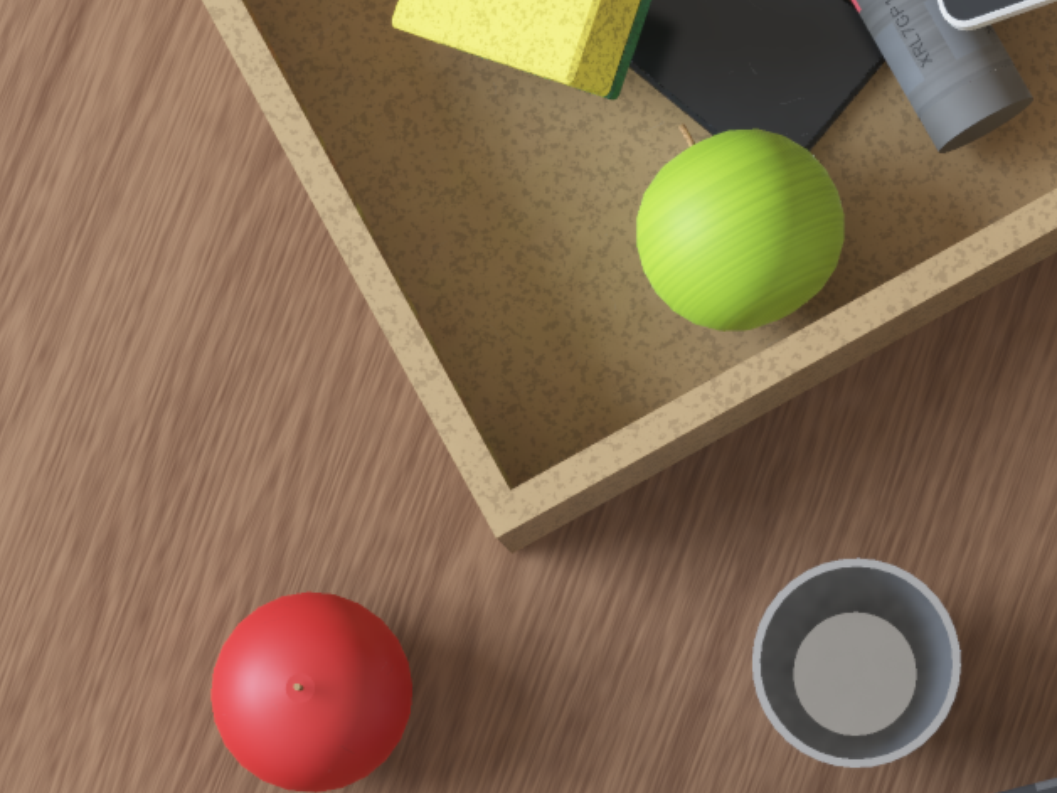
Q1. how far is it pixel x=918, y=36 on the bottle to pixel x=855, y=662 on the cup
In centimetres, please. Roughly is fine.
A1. 25 cm

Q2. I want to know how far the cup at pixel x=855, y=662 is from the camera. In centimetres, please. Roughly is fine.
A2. 158 cm

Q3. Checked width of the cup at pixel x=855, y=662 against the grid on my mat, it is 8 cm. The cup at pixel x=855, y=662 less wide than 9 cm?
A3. yes

